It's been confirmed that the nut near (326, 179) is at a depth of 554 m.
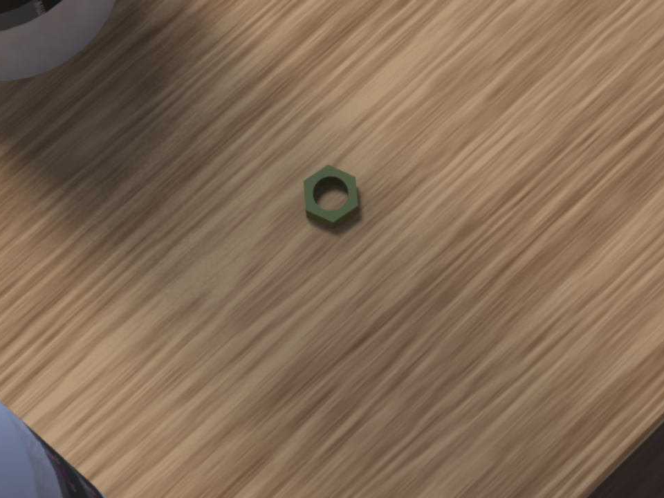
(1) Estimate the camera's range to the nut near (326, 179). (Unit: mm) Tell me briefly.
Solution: It looks closer to 554 mm, so I'd double-check that 554 m.
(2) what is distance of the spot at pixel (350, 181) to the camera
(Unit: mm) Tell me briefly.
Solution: The spot at pixel (350, 181) sits about 551 mm away.
